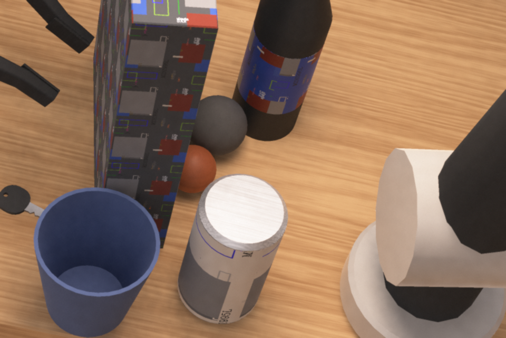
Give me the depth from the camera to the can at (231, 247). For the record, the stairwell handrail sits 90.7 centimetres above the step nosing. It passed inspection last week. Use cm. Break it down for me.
True span ≈ 6.4 cm
Edges: (190, 235), (272, 262)
Apparent span = √((272 − 190)² + (262 − 235)²) = 86 px
Focal length ≈ 1290 px
Depth = focal length × true span ÷ apparent span = 1290 × 6.4 ÷ 86 = 96.0 cm
